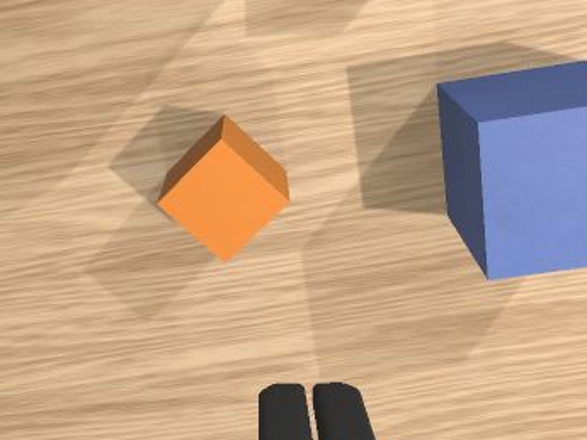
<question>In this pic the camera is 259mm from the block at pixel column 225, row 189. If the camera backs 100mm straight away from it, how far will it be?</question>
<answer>359mm</answer>
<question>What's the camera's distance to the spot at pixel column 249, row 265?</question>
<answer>309mm</answer>
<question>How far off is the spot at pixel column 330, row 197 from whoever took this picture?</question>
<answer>298mm</answer>
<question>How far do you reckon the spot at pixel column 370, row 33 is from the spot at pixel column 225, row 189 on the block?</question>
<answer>80mm</answer>
